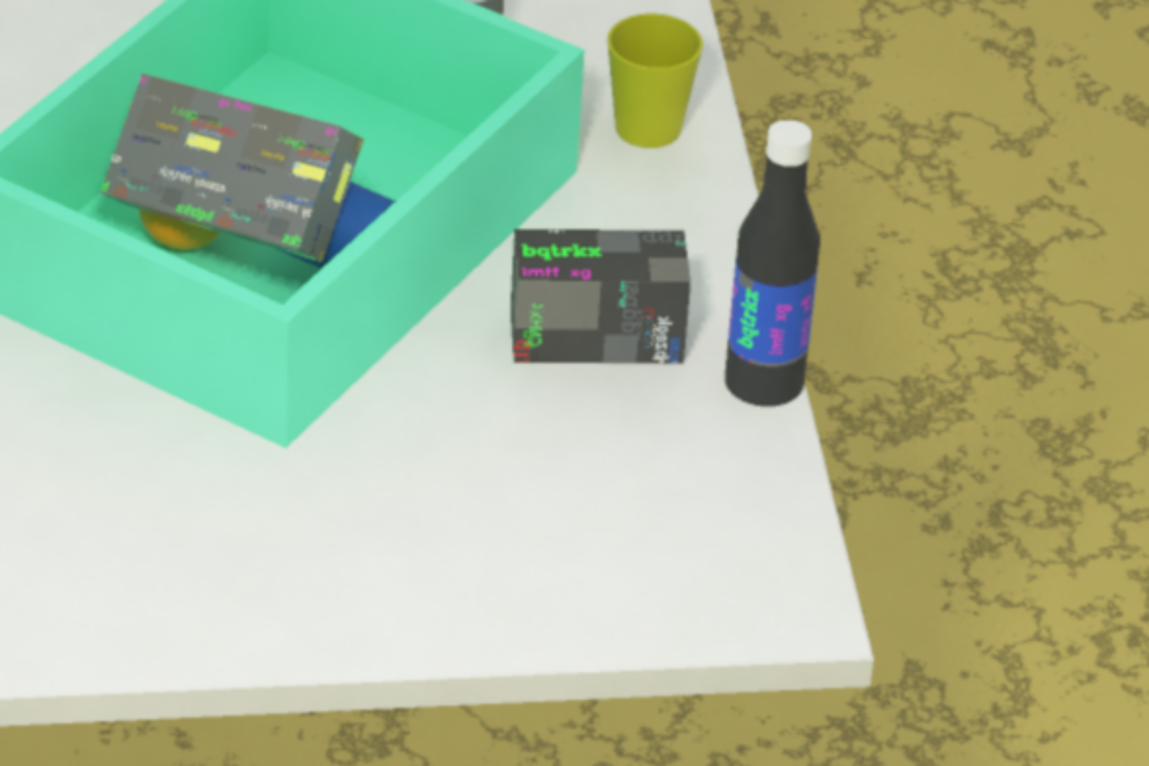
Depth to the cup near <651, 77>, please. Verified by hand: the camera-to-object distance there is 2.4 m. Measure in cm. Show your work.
Distance from the camera ≈ 240.0 cm (given)
No estimate is needed, so the answer is 240.0 cm.
